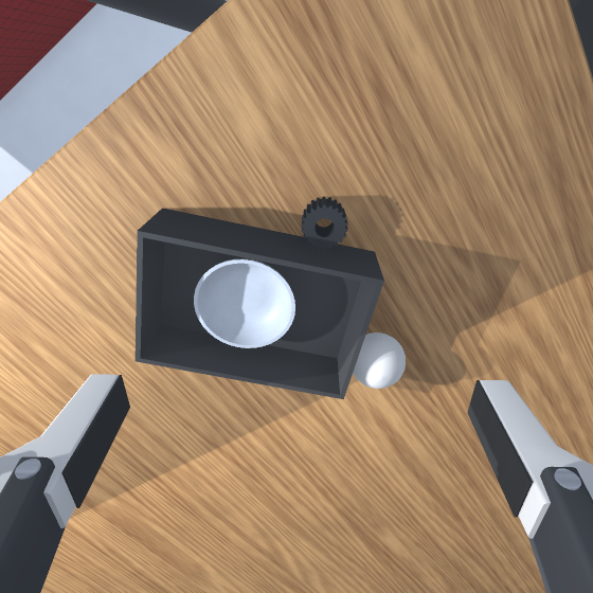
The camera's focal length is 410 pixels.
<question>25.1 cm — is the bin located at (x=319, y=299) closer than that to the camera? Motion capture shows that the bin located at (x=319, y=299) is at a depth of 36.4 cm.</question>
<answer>No.</answer>
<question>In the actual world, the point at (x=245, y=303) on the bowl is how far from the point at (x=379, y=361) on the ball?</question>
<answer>12.5 cm.</answer>
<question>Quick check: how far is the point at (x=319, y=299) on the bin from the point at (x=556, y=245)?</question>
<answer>19.7 cm.</answer>
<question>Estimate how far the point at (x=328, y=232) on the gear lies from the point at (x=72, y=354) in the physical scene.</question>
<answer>28.1 cm.</answer>
